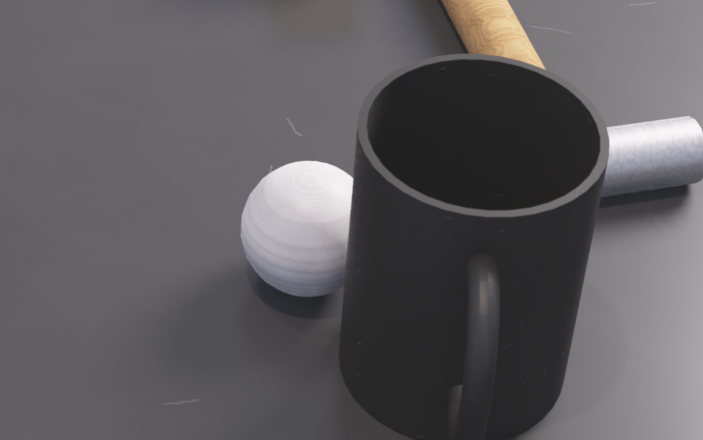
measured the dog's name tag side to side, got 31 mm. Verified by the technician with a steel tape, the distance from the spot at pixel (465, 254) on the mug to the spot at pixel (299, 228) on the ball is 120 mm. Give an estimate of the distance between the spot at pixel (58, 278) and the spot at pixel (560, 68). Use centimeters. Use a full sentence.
Measured point to point, the spot at pixel (58, 278) and the spot at pixel (560, 68) are 30.9cm apart.
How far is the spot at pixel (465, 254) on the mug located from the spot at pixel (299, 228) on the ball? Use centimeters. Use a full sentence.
A straight line from the spot at pixel (465, 254) on the mug to the spot at pixel (299, 228) on the ball would be 12cm long.
